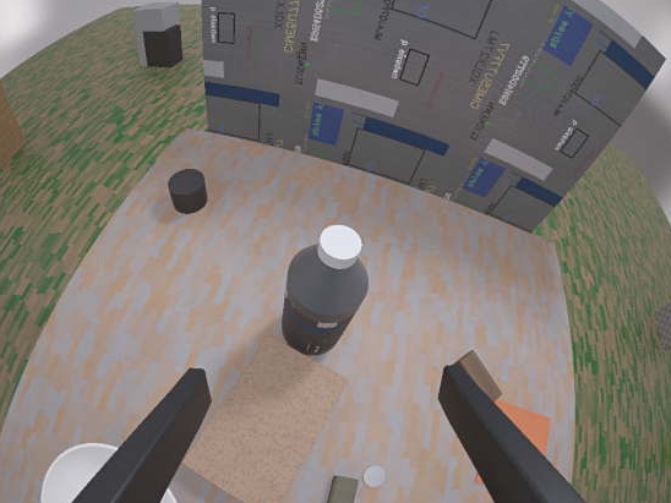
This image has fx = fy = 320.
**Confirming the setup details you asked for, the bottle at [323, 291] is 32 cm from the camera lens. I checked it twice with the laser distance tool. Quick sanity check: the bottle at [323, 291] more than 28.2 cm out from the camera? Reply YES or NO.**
YES.

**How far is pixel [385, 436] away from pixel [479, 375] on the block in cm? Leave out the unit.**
17.8

